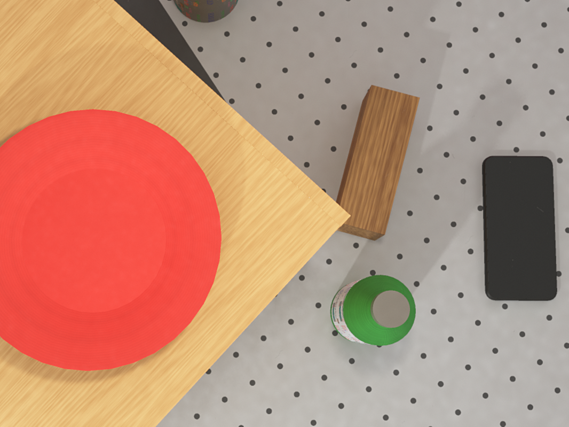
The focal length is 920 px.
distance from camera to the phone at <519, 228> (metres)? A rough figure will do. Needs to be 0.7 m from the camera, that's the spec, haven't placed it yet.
0.93 m
